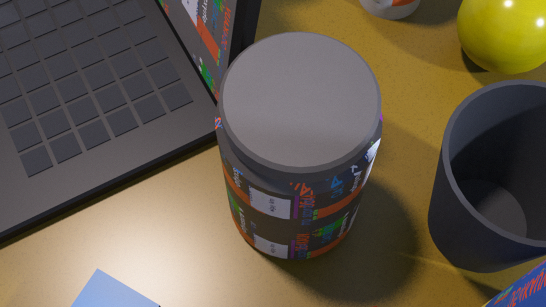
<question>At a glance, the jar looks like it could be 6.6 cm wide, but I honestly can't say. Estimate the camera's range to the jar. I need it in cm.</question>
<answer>27.5 cm.</answer>
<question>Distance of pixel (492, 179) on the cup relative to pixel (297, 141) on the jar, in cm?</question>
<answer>17.7 cm.</answer>
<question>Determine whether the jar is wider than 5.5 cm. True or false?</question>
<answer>True.</answer>
